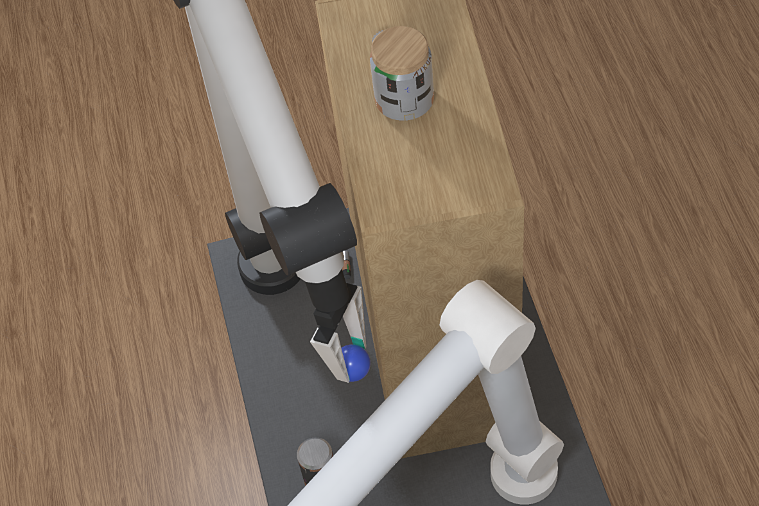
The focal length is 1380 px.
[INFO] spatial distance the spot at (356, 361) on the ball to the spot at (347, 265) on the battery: 0.46m.
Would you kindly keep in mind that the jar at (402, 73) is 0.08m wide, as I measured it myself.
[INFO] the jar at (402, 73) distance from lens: 1.79m.
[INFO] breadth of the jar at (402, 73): 0.08m.
